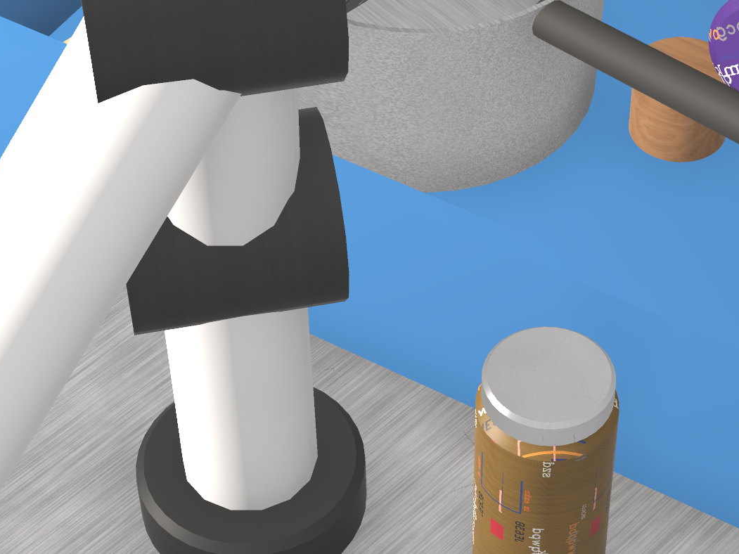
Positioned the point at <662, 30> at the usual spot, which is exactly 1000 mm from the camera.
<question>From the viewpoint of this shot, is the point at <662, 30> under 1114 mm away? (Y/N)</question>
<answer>Y</answer>
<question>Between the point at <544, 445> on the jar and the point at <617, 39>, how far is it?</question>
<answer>205 mm</answer>
